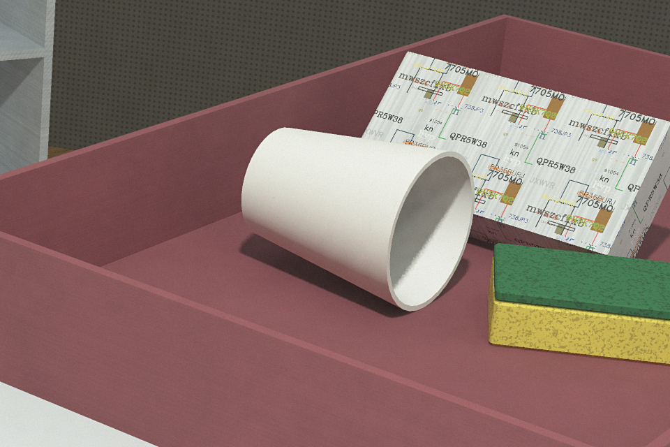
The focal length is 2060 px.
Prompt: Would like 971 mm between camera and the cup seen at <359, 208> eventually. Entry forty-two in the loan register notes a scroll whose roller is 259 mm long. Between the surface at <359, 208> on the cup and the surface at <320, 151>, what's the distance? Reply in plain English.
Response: As the crow flies, the surface at <359, 208> on the cup to the surface at <320, 151> is 50 mm.

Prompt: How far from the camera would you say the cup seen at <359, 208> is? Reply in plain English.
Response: Relative to the camera, the cup seen at <359, 208> sits at a depth of 1102 mm.

